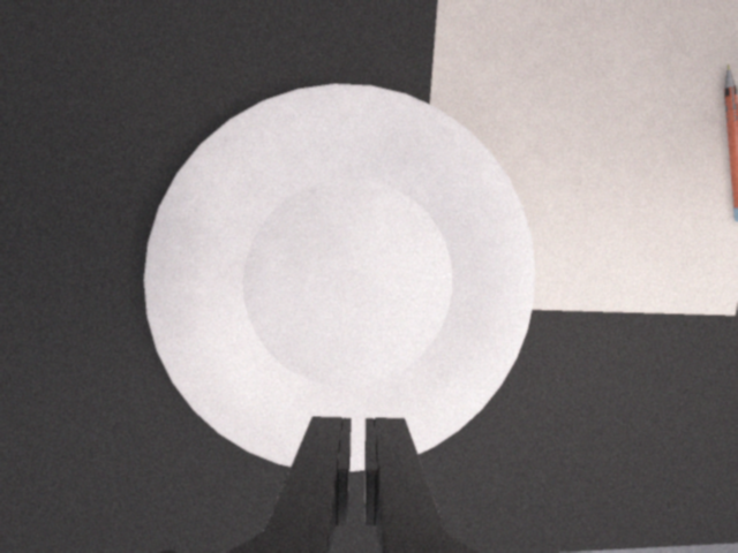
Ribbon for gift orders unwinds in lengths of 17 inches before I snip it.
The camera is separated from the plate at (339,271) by 11 inches.
